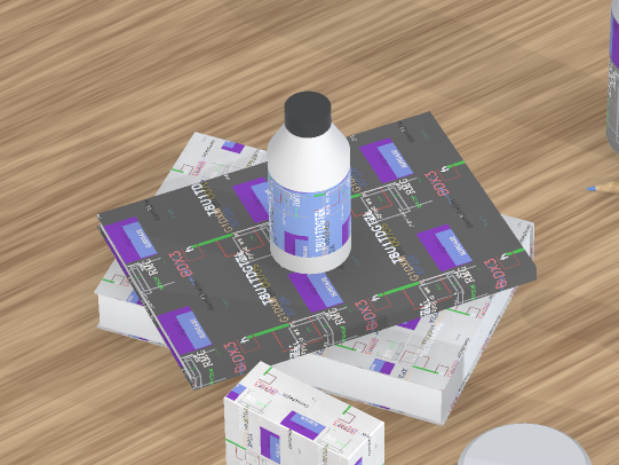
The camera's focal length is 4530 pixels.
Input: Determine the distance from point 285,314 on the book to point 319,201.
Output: around 0.08 metres
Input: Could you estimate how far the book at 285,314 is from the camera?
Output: around 2.91 metres
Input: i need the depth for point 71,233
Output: around 3.03 metres
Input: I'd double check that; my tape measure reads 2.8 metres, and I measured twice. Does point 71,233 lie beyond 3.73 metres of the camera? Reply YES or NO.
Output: NO
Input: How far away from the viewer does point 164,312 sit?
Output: around 2.69 metres
